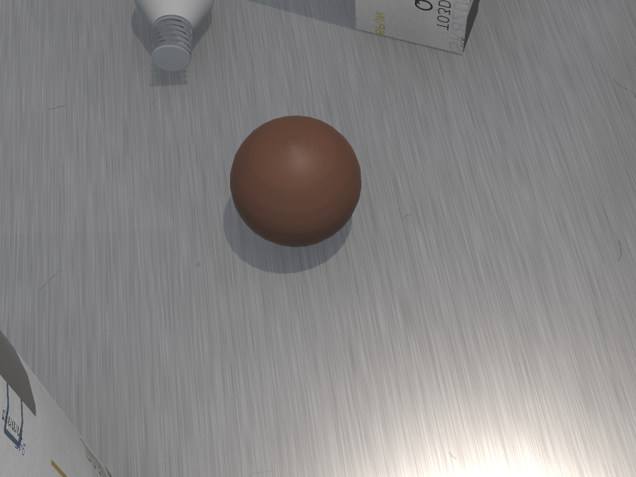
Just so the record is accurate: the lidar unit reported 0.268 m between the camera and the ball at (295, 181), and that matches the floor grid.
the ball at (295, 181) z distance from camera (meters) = 0.268
